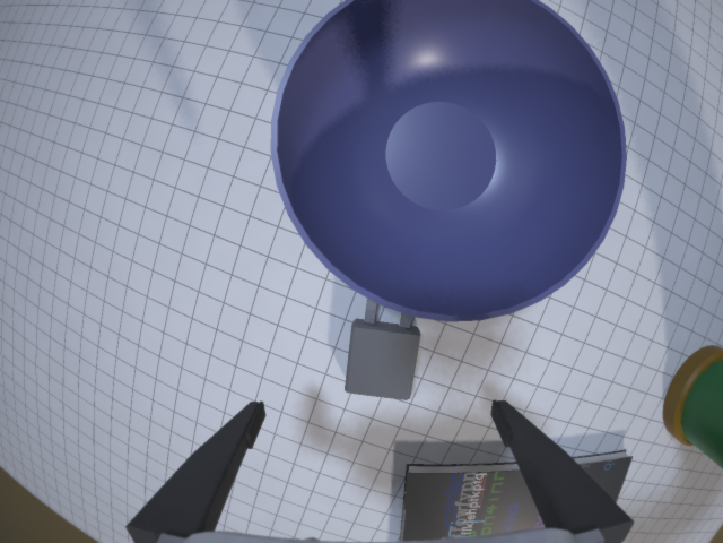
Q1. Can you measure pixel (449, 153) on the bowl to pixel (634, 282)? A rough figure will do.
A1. about 16 centimeters

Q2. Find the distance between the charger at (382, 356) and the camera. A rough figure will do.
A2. about 24 centimeters

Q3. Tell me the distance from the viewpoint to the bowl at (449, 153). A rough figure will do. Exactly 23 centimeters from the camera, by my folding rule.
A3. 23 centimeters

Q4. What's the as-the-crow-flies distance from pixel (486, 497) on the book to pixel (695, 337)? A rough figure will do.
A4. about 22 centimeters

